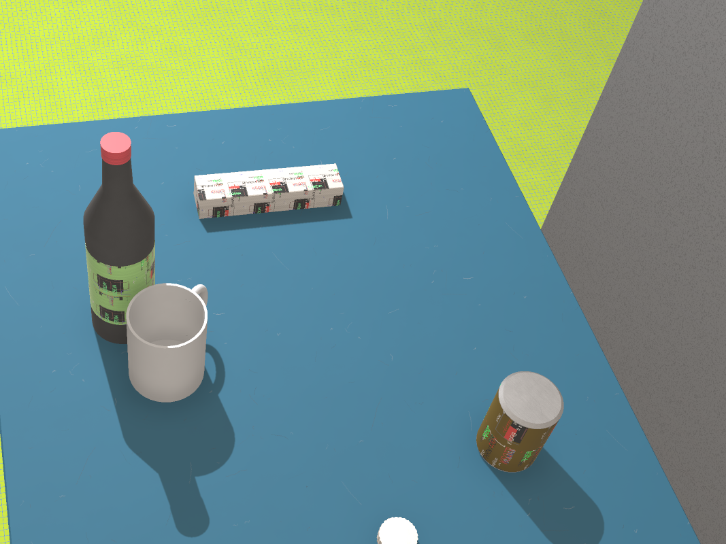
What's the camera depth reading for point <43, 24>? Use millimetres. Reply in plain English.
Point <43, 24> is at a depth of 2457 millimetres.
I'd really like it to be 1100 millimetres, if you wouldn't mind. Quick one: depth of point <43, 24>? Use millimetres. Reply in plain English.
Point <43, 24> sits 2457 millimetres from the camera.
